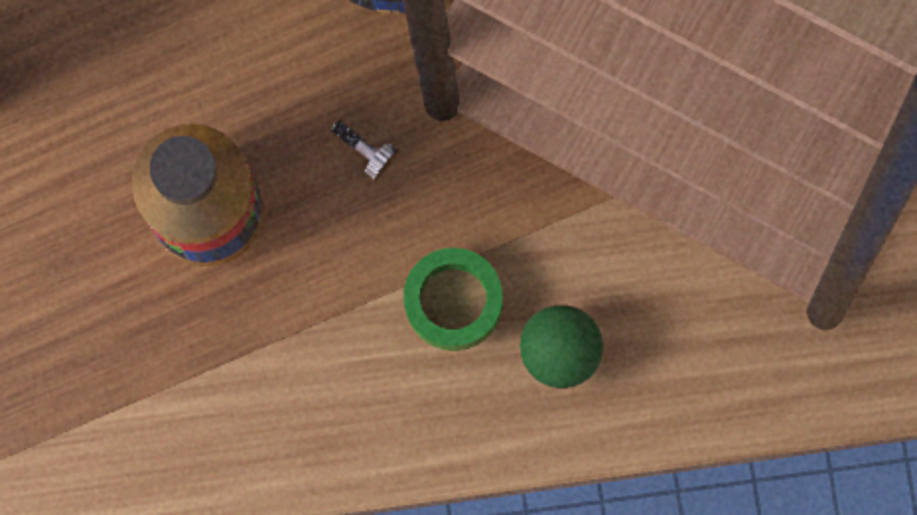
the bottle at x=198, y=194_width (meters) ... 0.05
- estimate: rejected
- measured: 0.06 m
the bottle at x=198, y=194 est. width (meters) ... 0.06
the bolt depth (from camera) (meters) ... 1.9
